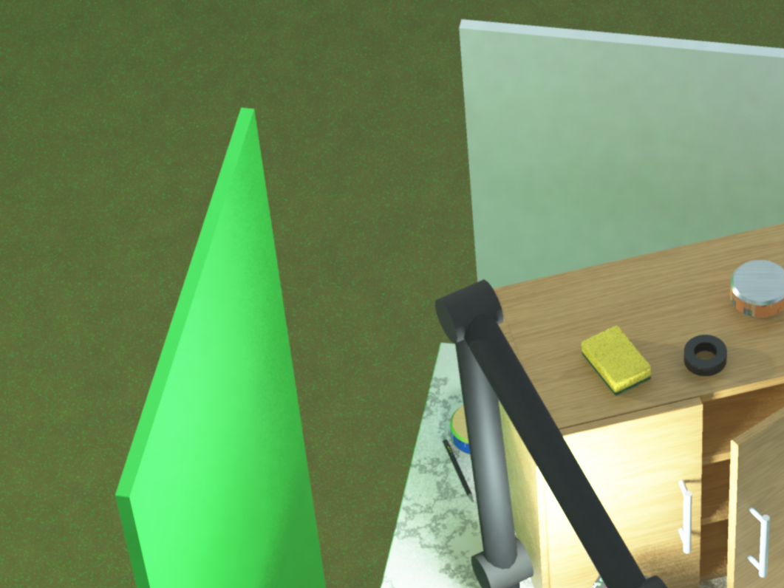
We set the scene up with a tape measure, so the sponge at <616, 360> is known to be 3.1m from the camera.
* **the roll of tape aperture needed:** 0.05m
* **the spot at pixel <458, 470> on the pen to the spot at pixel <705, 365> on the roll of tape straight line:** 0.47m
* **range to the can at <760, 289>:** 3.15m
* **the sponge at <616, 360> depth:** 3.1m
